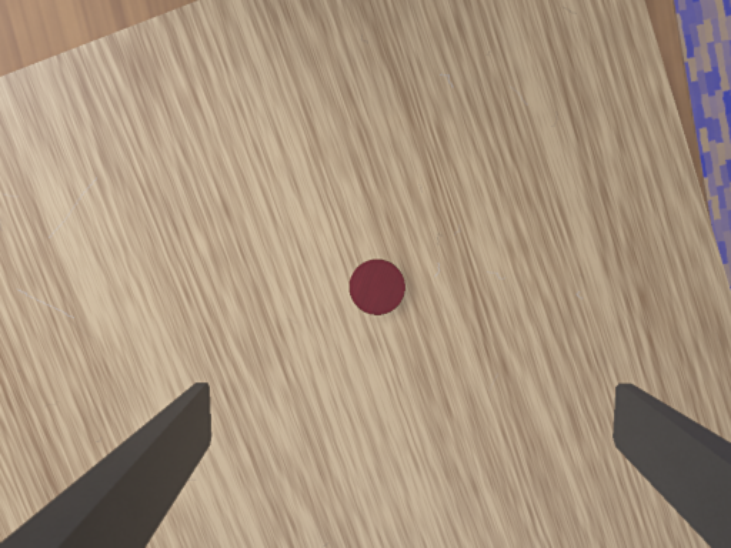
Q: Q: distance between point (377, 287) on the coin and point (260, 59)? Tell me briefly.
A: Roughly 0.114 meters.
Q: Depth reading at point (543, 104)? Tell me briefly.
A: Its depth is about 0.25 meters.
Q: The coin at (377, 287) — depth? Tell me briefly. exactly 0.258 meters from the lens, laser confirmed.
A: 0.258 meters, going by the figure you gave.
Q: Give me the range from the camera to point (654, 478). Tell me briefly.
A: 0.123 meters from the camera.
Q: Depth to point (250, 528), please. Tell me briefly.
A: That's 0.274 meters.
